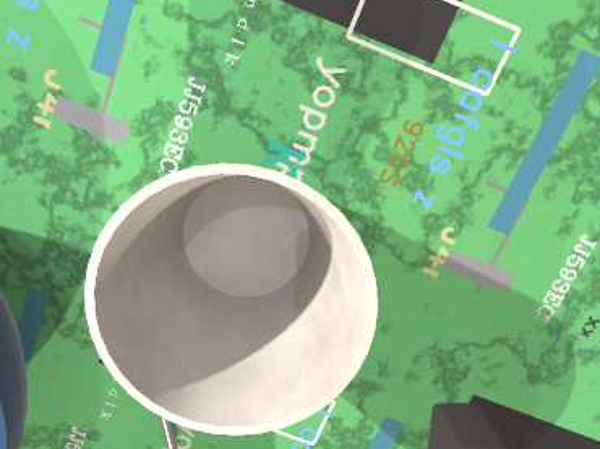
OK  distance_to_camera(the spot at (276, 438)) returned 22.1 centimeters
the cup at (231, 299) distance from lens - 19.7 centimeters
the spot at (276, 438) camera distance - 22.1 centimeters
